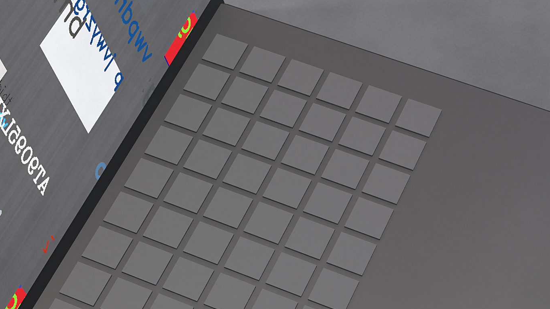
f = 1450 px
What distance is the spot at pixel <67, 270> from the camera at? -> ~60.4 centimetres.
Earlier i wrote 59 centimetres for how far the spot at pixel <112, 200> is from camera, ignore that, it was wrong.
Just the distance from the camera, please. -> ~62.3 centimetres.
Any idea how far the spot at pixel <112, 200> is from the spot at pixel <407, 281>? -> ~13.1 centimetres.
